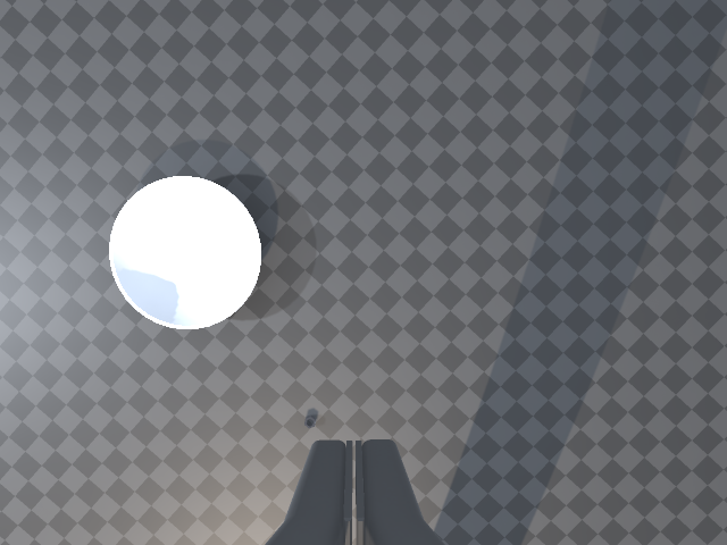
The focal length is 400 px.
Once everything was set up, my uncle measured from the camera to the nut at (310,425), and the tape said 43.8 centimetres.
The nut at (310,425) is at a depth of 43.8 centimetres.
